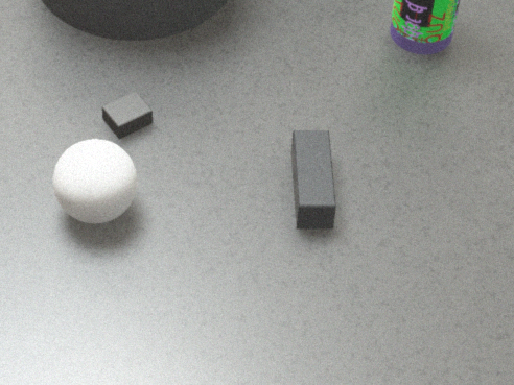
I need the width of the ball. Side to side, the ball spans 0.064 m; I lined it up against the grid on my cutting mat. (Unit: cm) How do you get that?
True size ≈ 6.4 cm (your figure)
There's nothing to calculate: the width is 6.4 cm.
